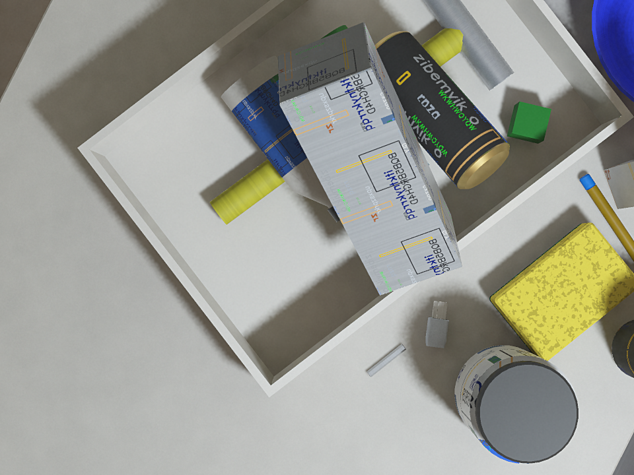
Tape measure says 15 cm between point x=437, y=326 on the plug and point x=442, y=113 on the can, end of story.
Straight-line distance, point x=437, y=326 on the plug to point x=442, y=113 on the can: 15 cm.
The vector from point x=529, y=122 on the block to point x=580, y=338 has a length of 14.4 cm.
